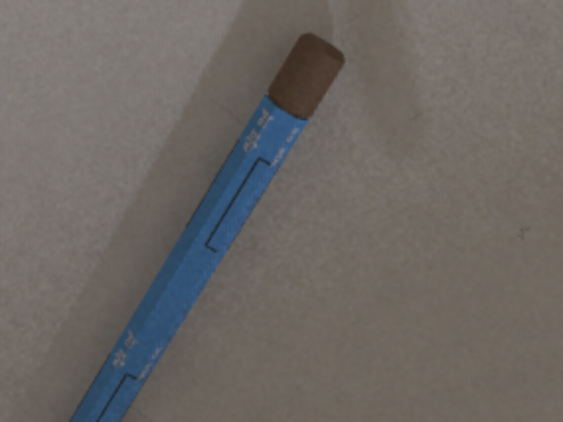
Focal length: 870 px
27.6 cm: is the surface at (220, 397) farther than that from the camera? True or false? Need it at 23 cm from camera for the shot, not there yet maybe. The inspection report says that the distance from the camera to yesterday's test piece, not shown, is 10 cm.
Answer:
False.
